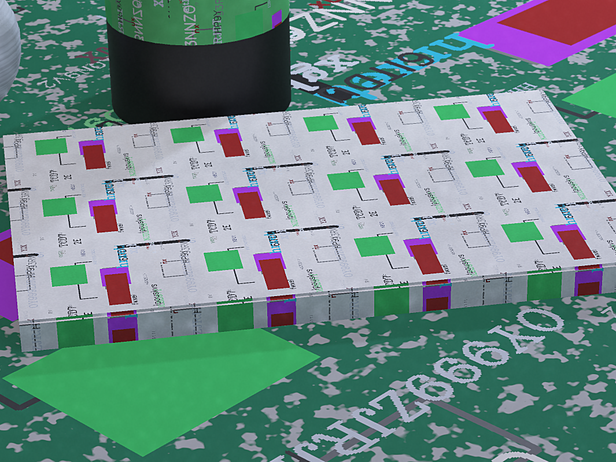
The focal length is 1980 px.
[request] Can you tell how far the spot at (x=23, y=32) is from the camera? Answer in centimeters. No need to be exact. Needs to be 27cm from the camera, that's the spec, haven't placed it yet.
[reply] 91
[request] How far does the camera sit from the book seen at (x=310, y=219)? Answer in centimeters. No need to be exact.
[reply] 71
